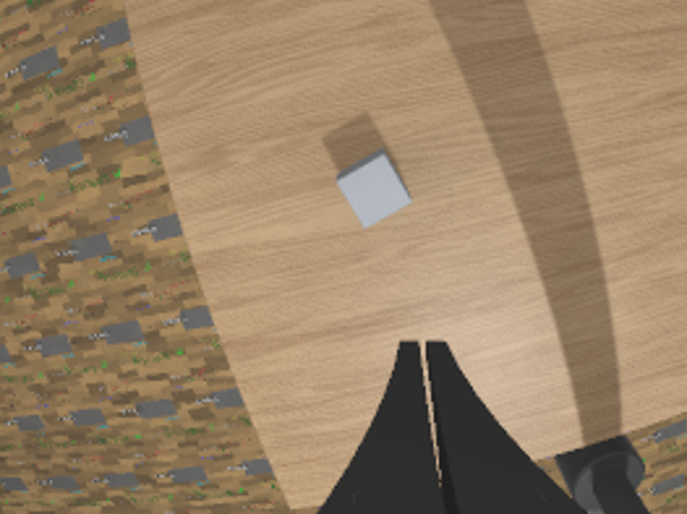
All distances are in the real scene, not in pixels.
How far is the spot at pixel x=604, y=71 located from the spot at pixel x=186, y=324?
About 1.015 m, straight-line.

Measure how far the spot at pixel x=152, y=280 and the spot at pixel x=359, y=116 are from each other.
Around 0.862 m.

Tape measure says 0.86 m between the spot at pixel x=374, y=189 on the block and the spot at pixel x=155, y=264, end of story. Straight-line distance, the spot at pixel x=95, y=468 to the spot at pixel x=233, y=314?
Straight line: 1.169 m.

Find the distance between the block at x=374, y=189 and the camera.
The camera is 0.421 m from the block at x=374, y=189.

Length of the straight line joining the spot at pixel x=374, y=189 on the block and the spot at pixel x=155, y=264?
I'll go with the given 0.86 m.

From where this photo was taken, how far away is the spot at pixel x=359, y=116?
It's 0.443 m away.

